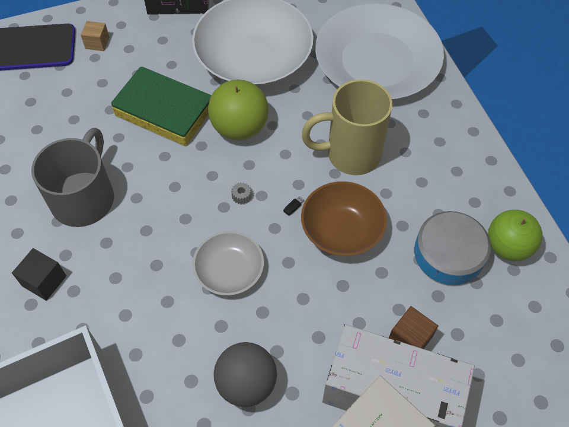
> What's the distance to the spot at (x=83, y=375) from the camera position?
Somewhere near 77.4 cm.
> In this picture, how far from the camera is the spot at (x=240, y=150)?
I'd estimate 92.9 cm.
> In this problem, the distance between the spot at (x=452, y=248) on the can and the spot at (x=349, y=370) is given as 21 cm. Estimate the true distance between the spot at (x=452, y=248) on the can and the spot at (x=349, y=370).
It comes to 21 cm.
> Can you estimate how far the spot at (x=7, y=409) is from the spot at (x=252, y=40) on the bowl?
I get 60 cm.
